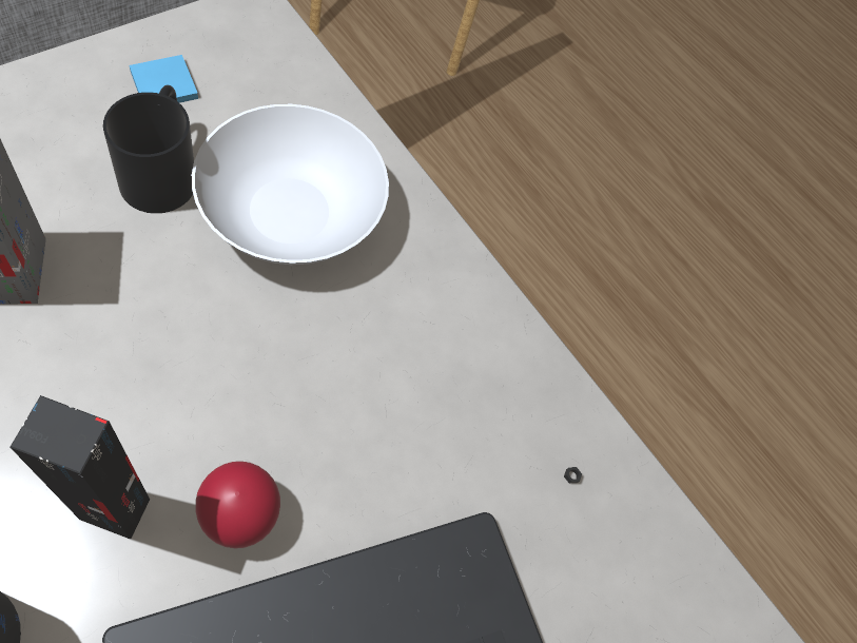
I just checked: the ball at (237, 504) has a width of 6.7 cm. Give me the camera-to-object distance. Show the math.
True size ~ 6.7 cm (your figure)
Edge pixels: (195, 504), (279, 504)
Apparent size = 279 - 195 = 84 px
Focal length ~ 750 px
Distance from the camera = focal length * true size / apparent size = 750 * 6.7 / 84 = 59.8 cm
